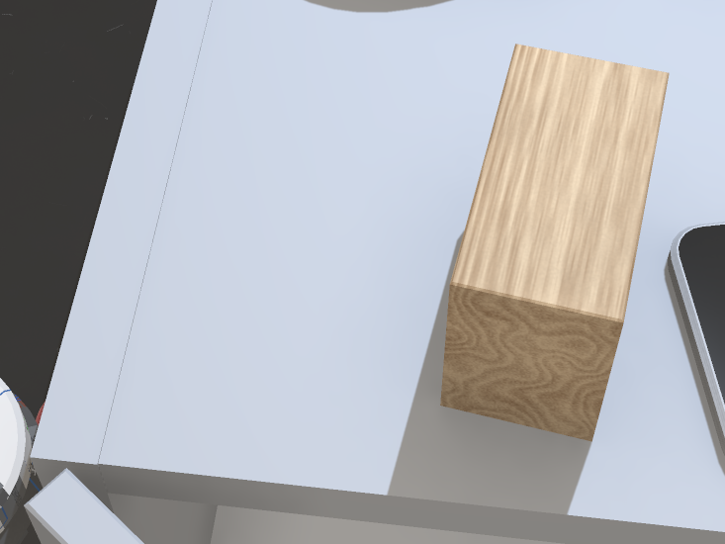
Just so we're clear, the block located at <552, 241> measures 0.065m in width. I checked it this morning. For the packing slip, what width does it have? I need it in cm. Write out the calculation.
Physical size = 6.5 cm (your figure)
No estimate is needed, so the answer is 6.5 cm.
